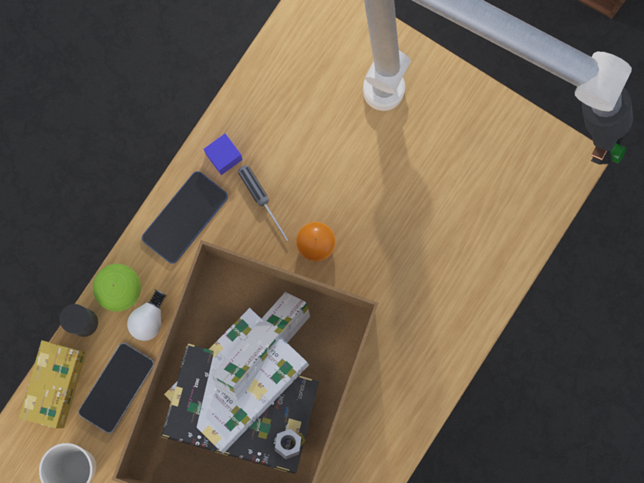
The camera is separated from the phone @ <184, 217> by 2.15 meters.
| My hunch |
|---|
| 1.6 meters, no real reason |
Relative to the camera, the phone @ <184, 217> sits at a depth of 2.15 meters.
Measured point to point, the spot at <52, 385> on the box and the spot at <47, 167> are 0.88 meters apart.
